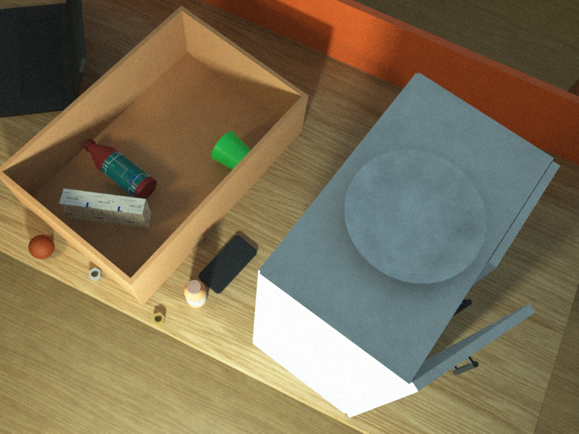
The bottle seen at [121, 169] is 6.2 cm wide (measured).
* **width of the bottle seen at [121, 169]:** 6.2 cm
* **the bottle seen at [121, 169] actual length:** 20.8 cm
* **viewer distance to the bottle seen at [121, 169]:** 145 cm
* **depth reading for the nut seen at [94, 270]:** 141.6 cm
